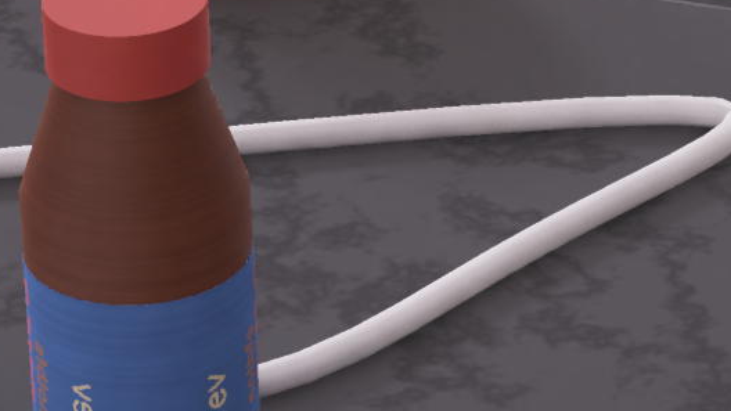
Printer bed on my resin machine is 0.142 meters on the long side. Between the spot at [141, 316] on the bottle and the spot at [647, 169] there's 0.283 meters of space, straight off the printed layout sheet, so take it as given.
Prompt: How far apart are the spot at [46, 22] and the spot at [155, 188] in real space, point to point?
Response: Approximately 0.048 meters.

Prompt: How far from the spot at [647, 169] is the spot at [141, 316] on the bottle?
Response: 0.283 meters.

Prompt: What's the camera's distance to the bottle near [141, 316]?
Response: Approximately 1.072 meters.

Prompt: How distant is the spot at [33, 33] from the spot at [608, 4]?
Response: Approximately 0.187 meters.

